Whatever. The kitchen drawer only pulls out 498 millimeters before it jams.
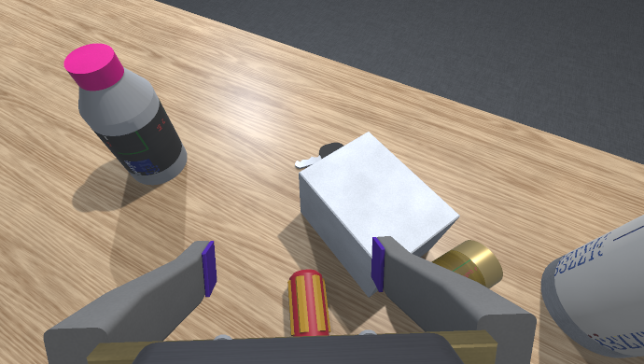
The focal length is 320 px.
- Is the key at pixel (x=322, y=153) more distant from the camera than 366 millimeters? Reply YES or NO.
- NO
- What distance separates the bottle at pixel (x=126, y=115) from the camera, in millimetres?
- 208 millimeters
